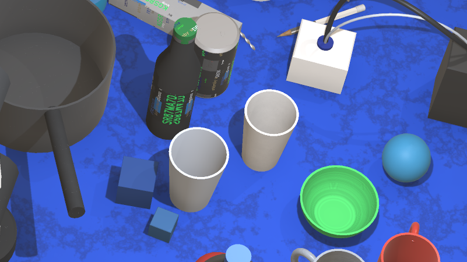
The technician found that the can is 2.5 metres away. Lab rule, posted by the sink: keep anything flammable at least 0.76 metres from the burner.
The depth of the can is 2.5 metres.
